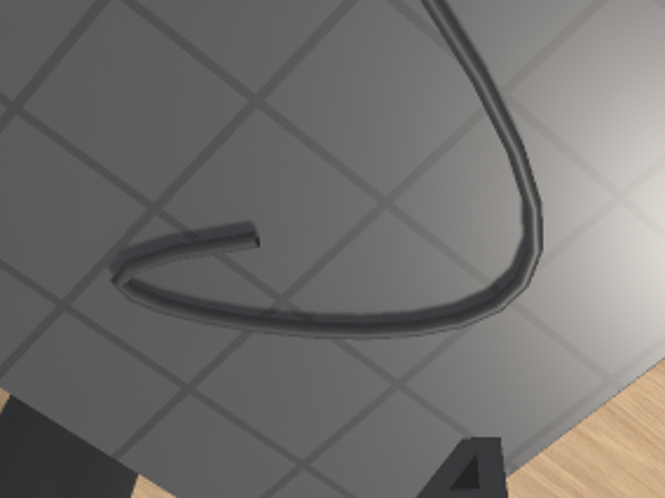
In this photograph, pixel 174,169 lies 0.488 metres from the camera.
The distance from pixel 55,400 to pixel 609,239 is 0.284 metres.
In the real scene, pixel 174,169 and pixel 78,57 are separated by 0.063 metres, point to point.
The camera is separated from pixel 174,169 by 0.488 metres.
